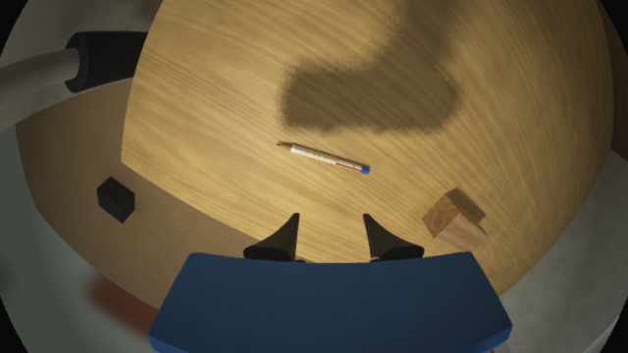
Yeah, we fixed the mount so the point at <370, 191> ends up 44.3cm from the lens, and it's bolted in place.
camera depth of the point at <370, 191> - 44.3cm
